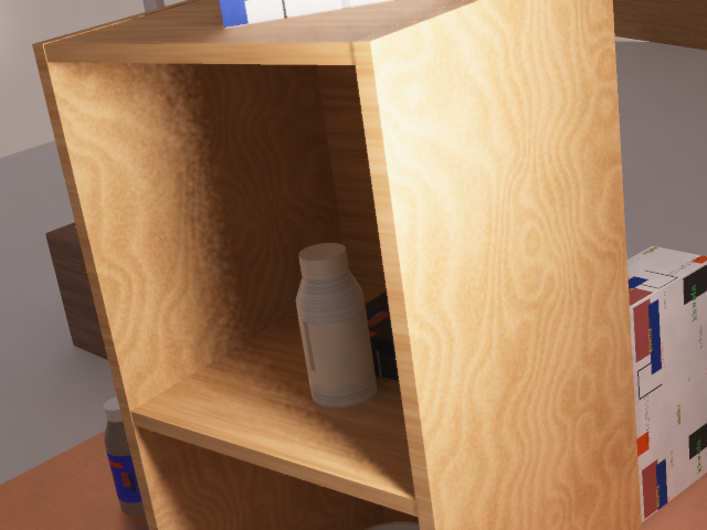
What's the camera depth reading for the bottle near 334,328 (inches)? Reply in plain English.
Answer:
I'd estimate 27.4 inches.
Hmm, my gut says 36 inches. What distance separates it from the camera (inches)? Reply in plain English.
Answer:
27.4 inches.
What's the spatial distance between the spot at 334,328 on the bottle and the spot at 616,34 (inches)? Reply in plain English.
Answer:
Close to 231.9 inches.
